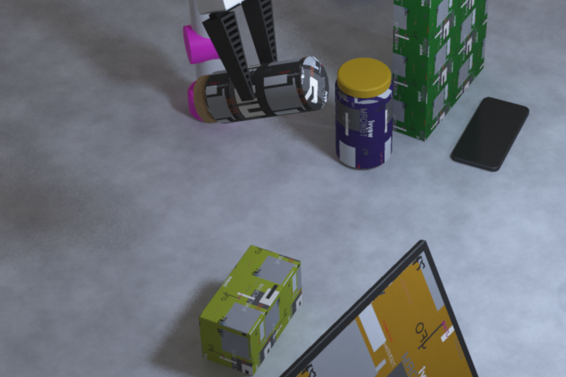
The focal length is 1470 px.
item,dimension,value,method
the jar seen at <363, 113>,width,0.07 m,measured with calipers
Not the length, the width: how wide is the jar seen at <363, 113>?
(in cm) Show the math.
Physical span ~ 7.0 cm (your figure)
So the width is 7.0 cm.
